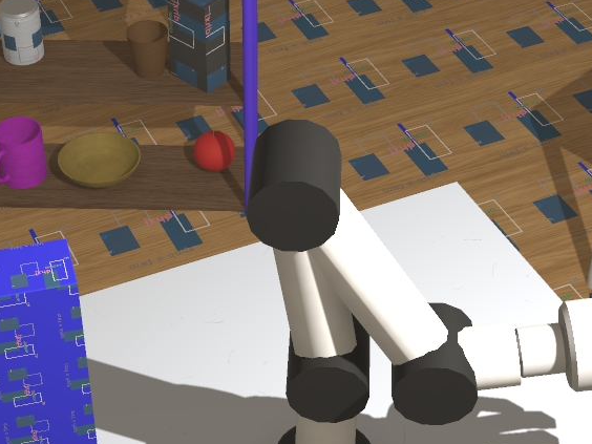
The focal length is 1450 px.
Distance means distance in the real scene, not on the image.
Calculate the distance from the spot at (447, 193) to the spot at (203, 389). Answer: 16.3 in
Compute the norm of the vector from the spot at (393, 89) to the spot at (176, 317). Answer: 63.3 in
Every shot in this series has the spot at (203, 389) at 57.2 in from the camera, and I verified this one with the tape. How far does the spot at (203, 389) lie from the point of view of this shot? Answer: 57.2 in
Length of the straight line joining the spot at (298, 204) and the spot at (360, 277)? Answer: 3.7 in
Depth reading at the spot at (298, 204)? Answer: 43.3 in
